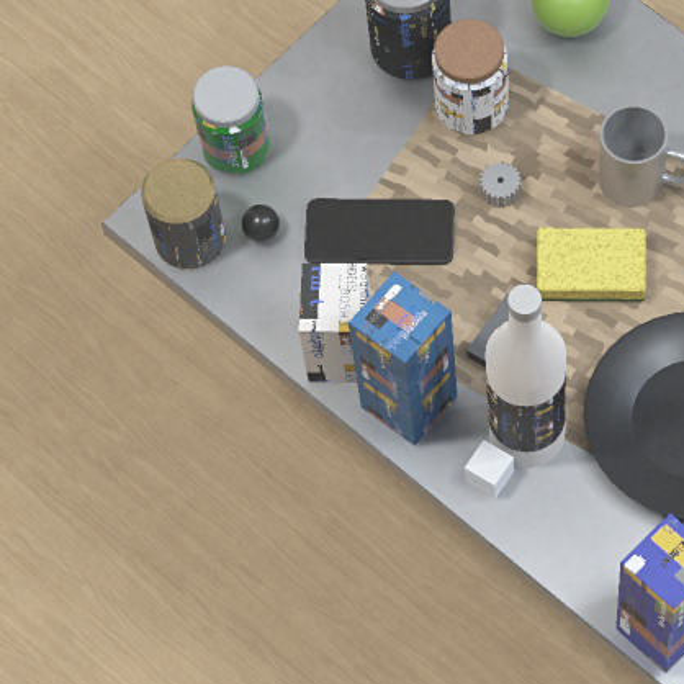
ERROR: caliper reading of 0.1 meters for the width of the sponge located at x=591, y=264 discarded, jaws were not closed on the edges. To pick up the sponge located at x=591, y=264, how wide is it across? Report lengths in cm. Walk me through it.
Depth ≈ 276.9 cm
Edge pixels: (590, 228), (590, 300)
Size in the image = 300 − 228 = 72 px
Focal length ≈ 2710 px
Real size = depth × size in the image / focal length = 276.9 × 72 / 2710 = 7.4 cm
